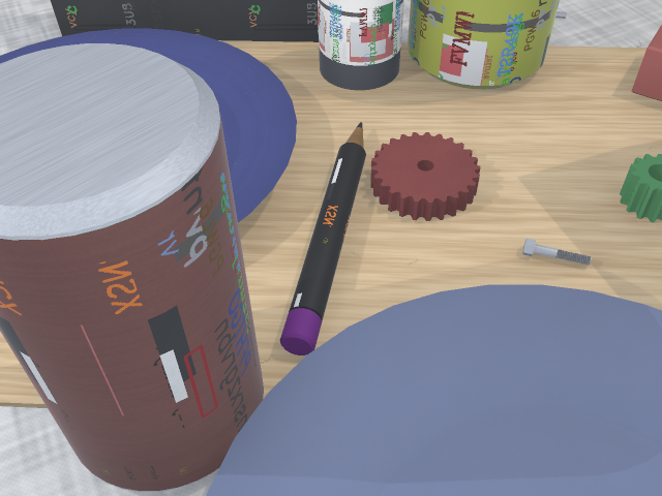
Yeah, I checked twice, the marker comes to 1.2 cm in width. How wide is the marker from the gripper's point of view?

1.2 cm

